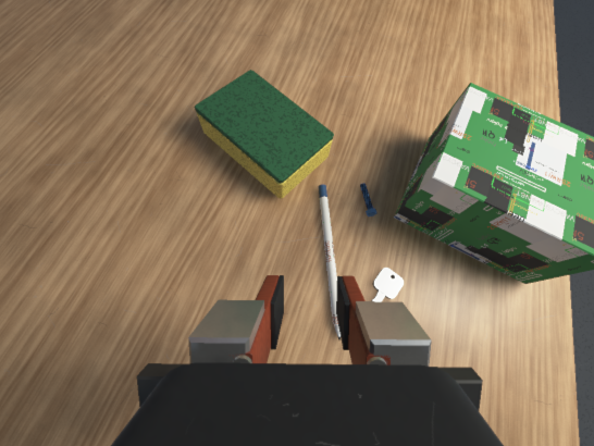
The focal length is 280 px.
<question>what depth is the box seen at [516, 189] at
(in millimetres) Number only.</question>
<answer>197</answer>
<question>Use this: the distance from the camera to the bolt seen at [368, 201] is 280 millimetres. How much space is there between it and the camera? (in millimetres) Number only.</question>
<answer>280</answer>
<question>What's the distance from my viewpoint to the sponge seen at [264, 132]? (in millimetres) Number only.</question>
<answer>268</answer>
